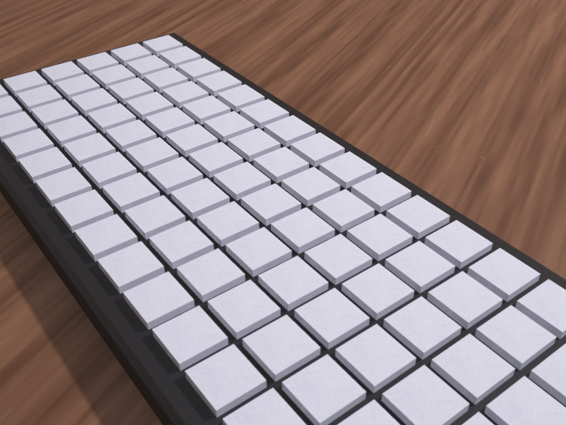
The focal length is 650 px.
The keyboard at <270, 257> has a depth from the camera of 215 millimetres.
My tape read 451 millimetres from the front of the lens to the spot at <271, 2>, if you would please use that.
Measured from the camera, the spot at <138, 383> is 187 millimetres away.
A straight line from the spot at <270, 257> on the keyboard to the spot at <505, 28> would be 281 millimetres long.
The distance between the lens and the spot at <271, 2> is 451 millimetres.
